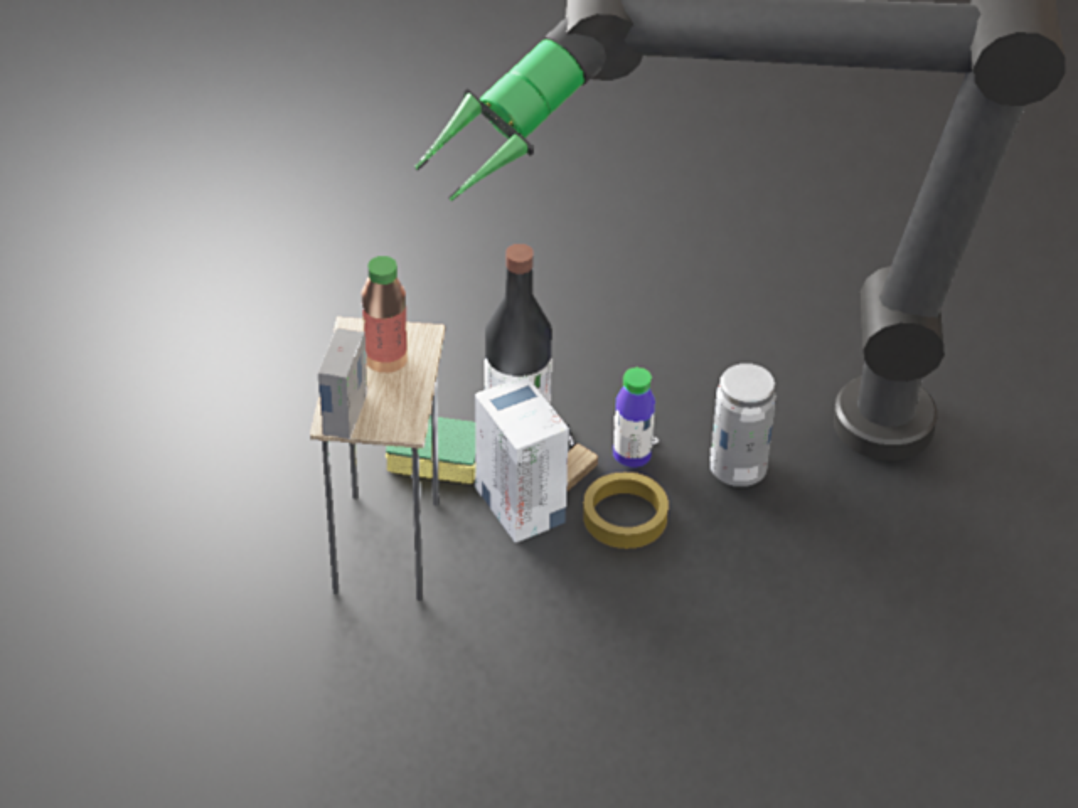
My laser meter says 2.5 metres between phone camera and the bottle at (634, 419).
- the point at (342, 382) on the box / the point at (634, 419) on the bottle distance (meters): 0.5
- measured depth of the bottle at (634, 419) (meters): 2.5
